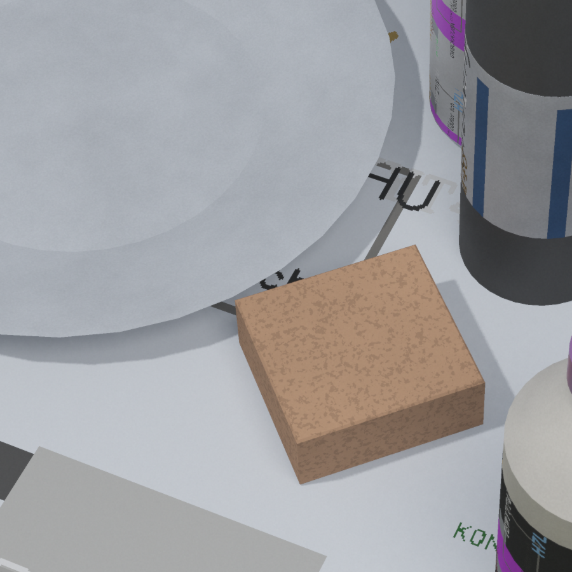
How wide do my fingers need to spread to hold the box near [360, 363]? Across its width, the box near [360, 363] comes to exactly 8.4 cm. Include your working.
Physical size = 8.4 cm (from the question)
There's nothing to calculate: the width is 8.4 cm.
